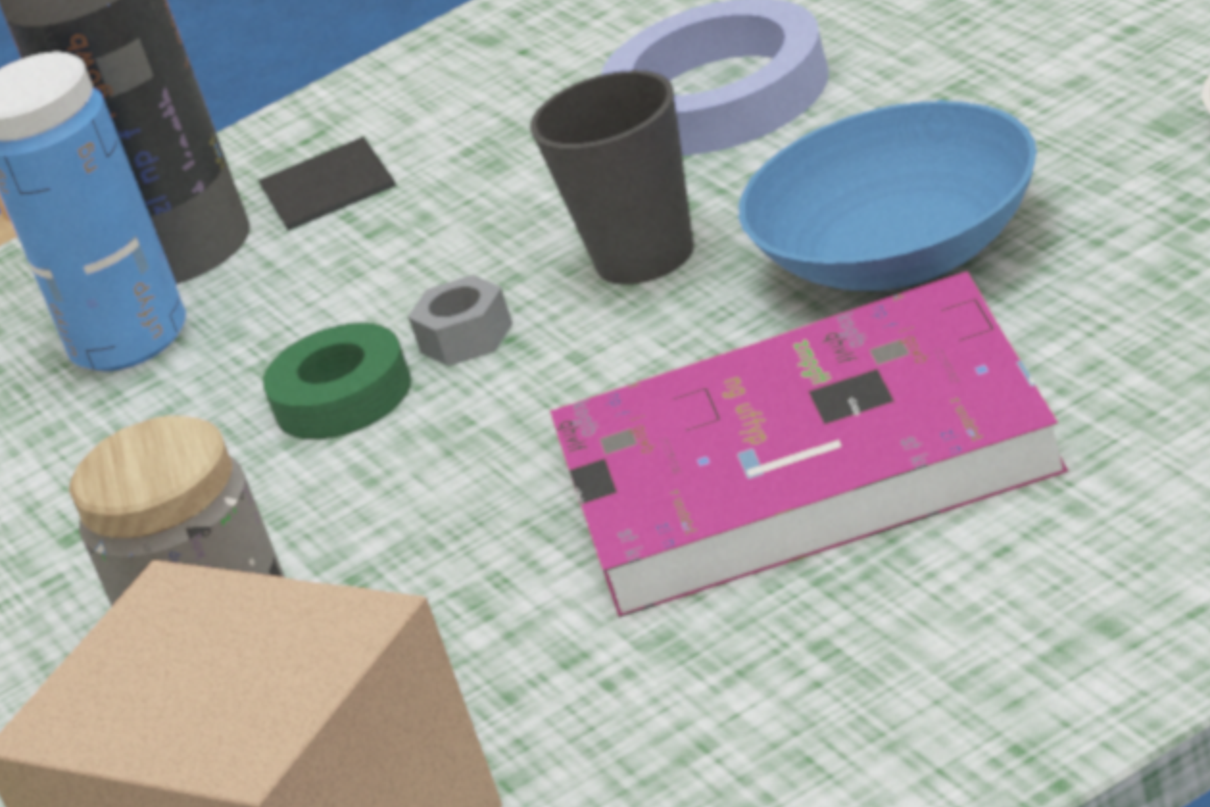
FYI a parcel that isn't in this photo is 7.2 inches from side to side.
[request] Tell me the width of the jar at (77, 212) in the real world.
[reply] 2.4 inches.
